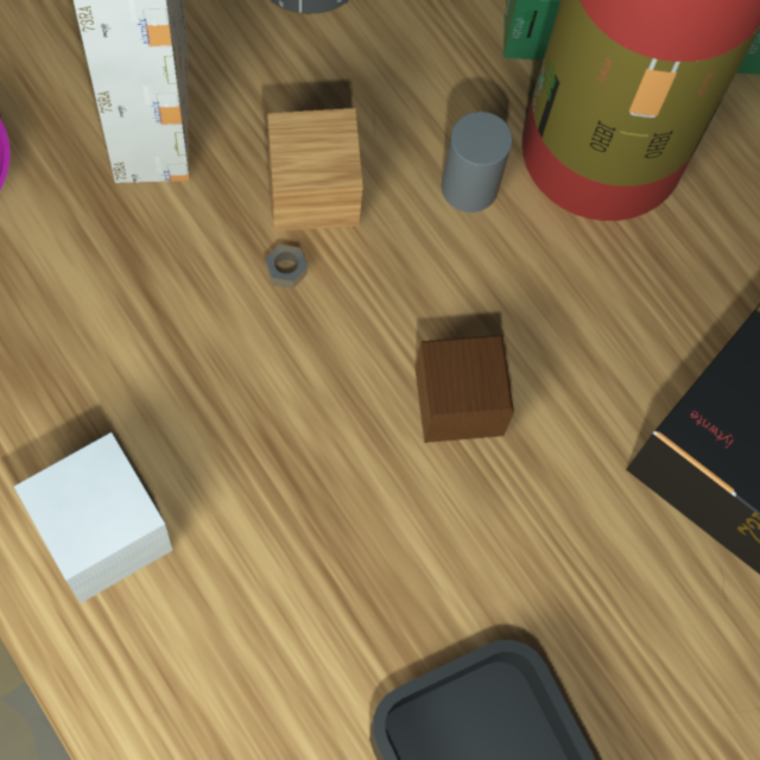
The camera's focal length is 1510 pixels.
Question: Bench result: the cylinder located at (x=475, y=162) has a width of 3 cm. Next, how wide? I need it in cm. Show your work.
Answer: True size ≈ 3.0 cm (as stated)
Answer: 3.0 cm
